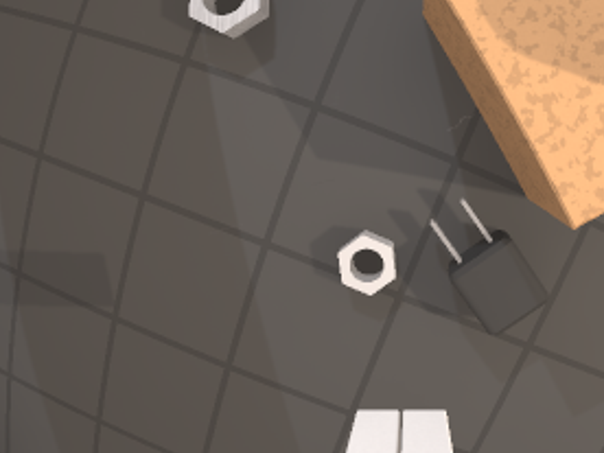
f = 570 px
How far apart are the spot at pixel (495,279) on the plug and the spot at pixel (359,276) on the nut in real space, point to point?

5 centimeters

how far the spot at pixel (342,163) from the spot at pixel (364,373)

8.2 centimeters

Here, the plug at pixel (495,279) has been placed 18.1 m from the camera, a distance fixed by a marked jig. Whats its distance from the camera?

That 18.1 m doesn't fit this picture. I'd estimate 18.1 centimeters.

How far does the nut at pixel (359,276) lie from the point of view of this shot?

20.6 centimeters

